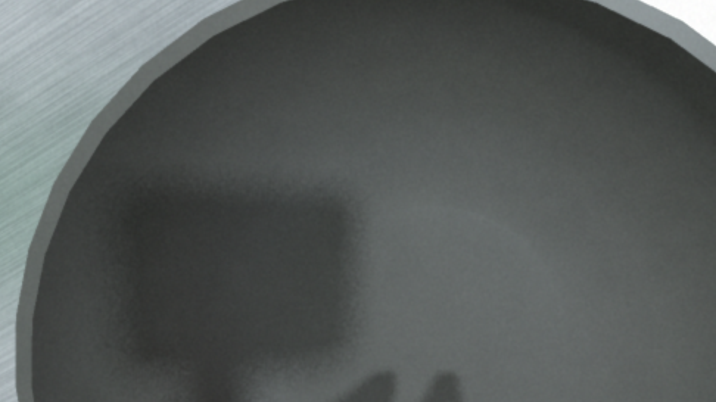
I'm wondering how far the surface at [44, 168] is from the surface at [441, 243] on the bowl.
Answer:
9.1 centimeters
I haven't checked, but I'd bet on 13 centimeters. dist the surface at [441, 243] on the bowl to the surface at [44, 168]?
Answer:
9.1 centimeters
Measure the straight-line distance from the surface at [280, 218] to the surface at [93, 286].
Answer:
3.9 centimeters
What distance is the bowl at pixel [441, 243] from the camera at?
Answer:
14.4 centimeters
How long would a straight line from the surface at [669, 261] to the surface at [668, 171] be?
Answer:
1.9 centimeters
